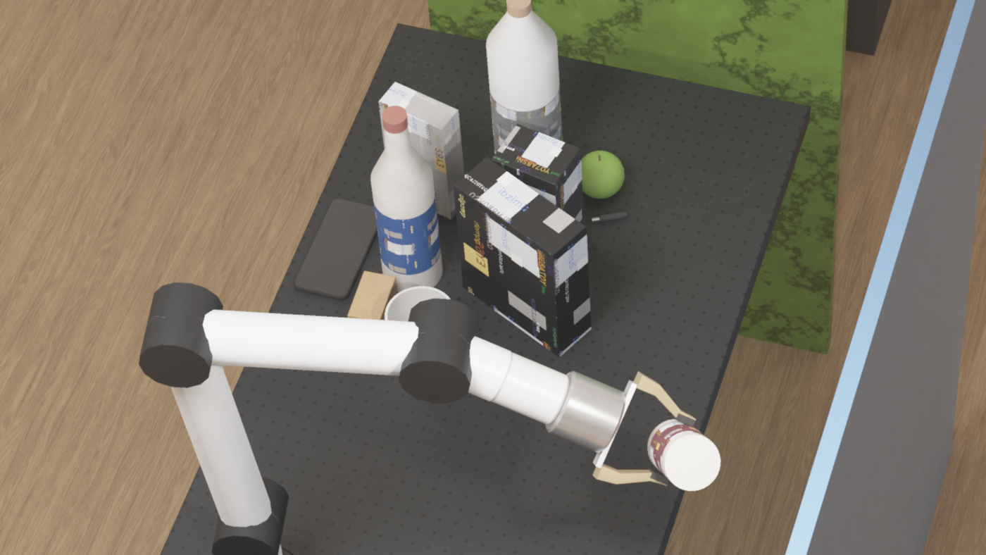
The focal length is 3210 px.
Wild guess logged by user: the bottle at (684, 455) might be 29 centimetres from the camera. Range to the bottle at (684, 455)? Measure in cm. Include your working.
Real size: about 5.8 cm
Edge pixels: (664, 474), (703, 435)
Size in pixels = sqrt((703 - 664)^2 + (474 - 435)^2) = 55 px
Depth = focal length * real size / size in pixels = 3210 * 5.8 / 55 = 338.5 cm
